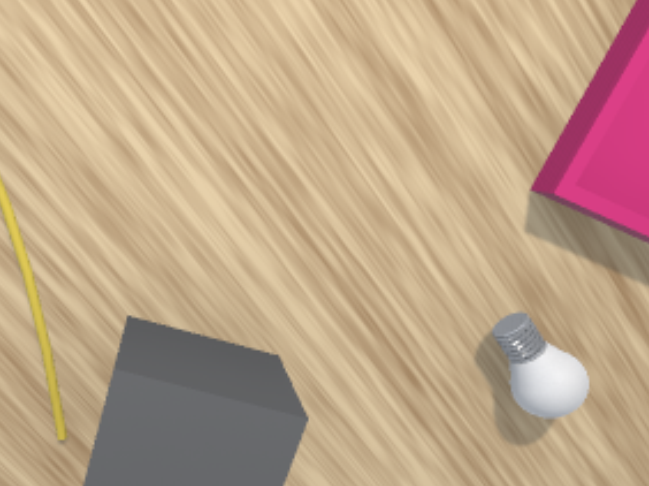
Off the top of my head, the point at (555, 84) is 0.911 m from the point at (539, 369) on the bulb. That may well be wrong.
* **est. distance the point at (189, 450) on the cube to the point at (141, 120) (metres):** 0.1
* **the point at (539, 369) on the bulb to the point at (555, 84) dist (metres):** 0.085
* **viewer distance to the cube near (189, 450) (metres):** 0.167
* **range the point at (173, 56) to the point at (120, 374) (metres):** 0.096
